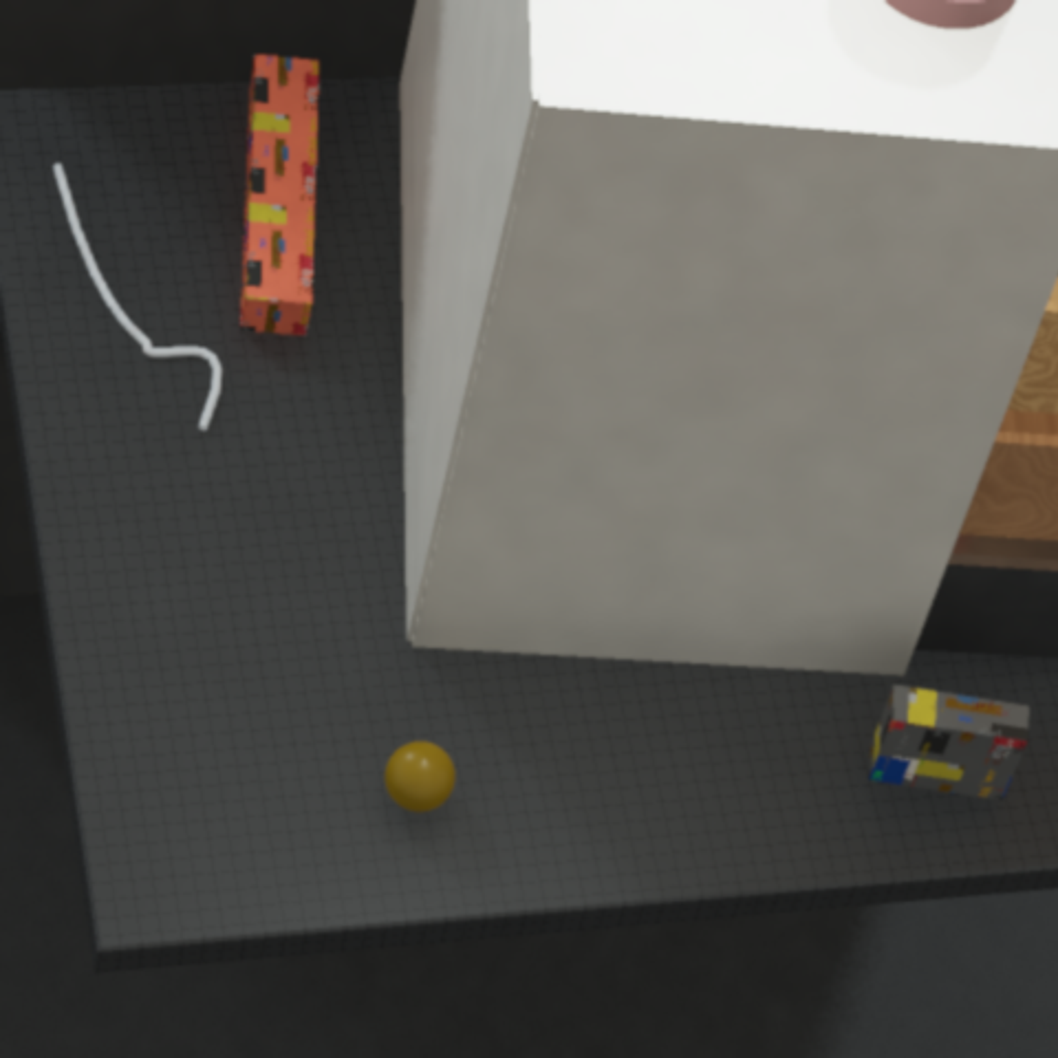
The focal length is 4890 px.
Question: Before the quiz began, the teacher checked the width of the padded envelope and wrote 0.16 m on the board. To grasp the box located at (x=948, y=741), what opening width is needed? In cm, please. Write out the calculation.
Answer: Depth: about 305.1 cm
Opposite edges: (875, 731), (1021, 754)
Apparent size = sqrt((1021 - 875)^2 + (754 - 731)^2) = 148 px
Real size = depth * apparent size / focal length = 305.1 * 148 / 4890 = 9.2 cm
